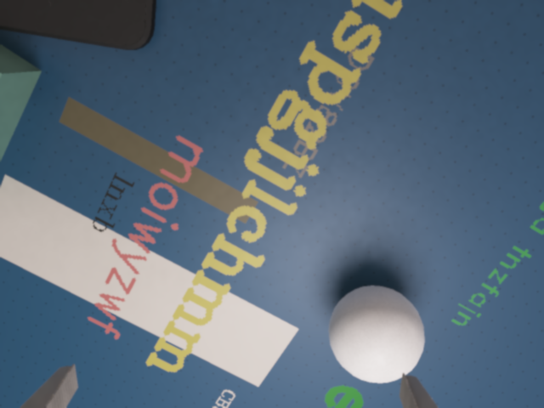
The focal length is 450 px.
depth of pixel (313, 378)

24.2 centimeters

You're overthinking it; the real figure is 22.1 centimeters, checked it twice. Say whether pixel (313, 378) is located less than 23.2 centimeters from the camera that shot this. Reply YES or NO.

YES

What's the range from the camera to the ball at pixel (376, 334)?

16.9 centimeters

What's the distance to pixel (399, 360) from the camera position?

16.9 centimeters

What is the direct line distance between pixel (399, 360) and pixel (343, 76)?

11.1 centimeters

